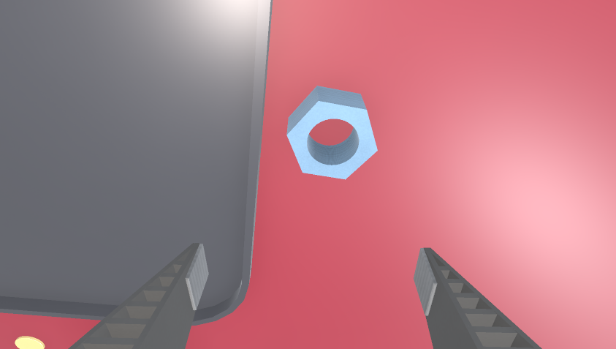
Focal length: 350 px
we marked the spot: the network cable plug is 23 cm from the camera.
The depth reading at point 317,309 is 26.8 cm.
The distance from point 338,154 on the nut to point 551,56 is 11 cm.
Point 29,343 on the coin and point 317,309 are 23.9 cm apart.
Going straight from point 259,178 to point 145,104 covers 7 cm.
